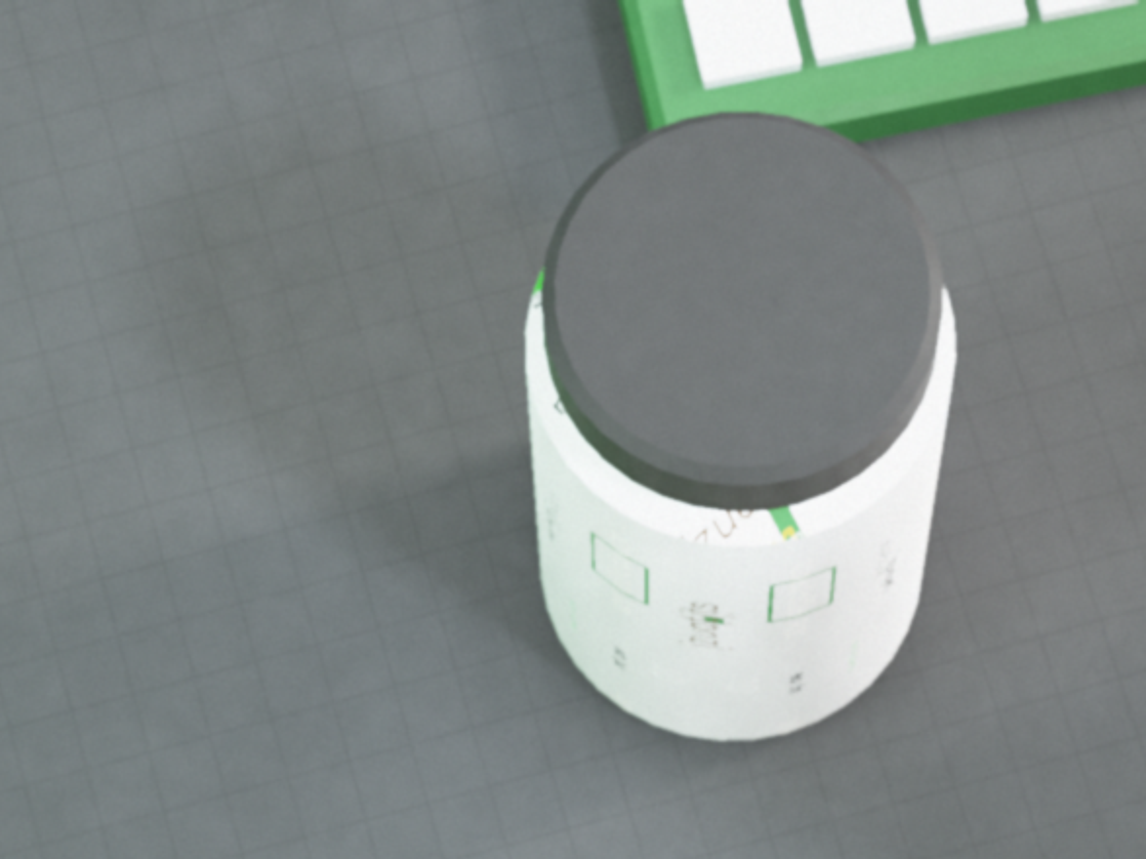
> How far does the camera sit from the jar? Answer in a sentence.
It's 26.4 inches away.
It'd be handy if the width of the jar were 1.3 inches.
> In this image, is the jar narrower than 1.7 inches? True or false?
false
